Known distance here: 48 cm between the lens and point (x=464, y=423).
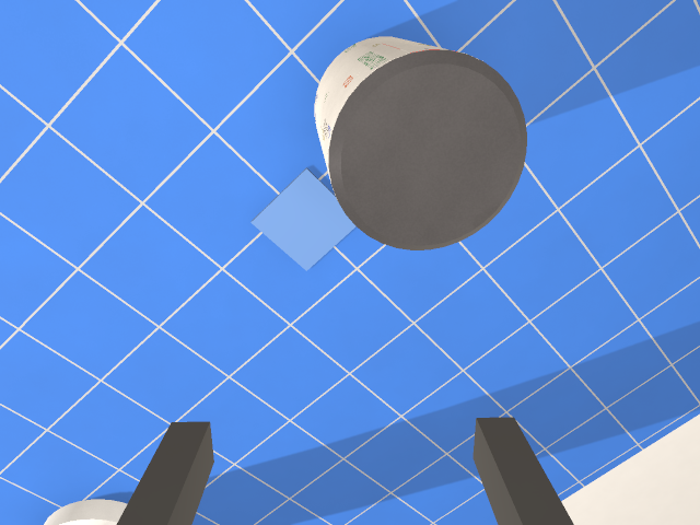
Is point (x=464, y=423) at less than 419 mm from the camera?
No
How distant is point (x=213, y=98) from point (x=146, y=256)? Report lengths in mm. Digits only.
126
